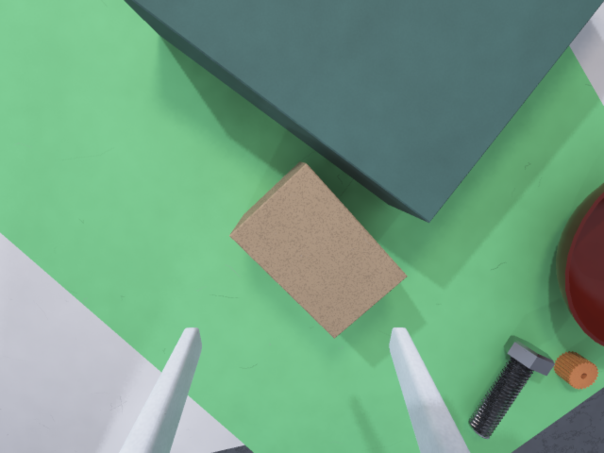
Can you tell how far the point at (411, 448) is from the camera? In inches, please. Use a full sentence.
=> Measured from the camera, the point at (411, 448) is 12.1 in away.
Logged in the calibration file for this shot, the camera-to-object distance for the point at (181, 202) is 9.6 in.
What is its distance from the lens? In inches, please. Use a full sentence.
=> Along the camera's viewing axis, the point at (181, 202) is 9.6 in out.
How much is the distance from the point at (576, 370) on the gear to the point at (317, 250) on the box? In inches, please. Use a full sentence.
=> As the crow flies, the point at (576, 370) on the gear to the point at (317, 250) on the box is 10.8 in.
